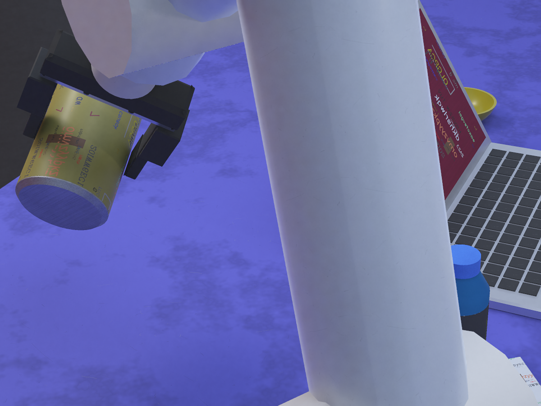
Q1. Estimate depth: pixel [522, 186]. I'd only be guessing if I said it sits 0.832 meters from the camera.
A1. 1.097 meters

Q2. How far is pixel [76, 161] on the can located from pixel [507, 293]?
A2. 0.403 meters

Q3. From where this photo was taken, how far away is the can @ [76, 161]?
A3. 0.785 meters

